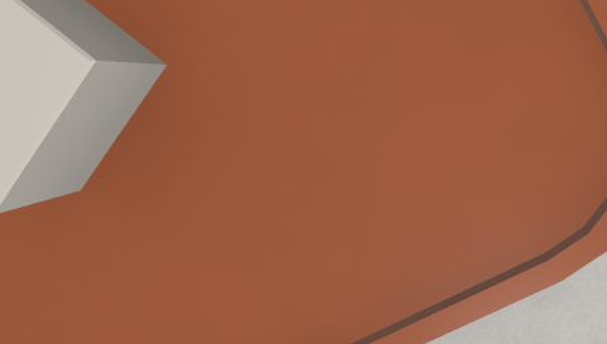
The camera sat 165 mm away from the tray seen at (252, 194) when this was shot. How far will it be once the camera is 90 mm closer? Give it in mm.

75 mm

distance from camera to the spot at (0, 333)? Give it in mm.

around 180 mm

